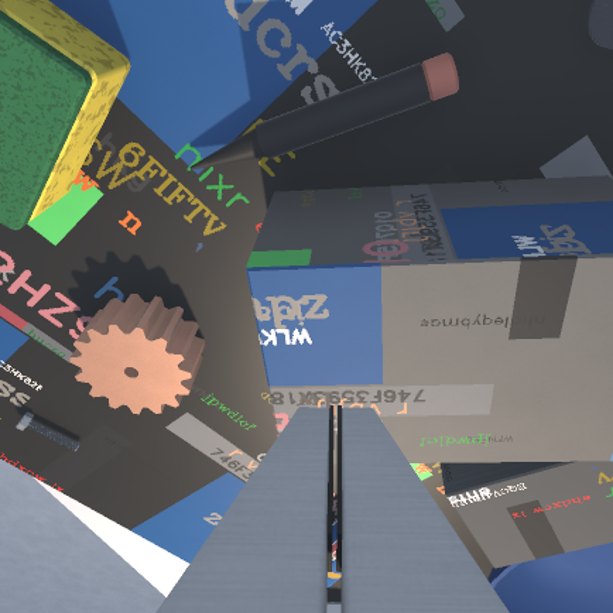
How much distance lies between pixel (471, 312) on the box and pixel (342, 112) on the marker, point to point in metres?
That's roughly 0.076 metres.
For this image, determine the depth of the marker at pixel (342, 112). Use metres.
Roughly 0.154 metres from the viewpoint.
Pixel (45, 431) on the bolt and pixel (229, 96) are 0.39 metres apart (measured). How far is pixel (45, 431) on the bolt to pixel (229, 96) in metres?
You said it's 0.39 metres.
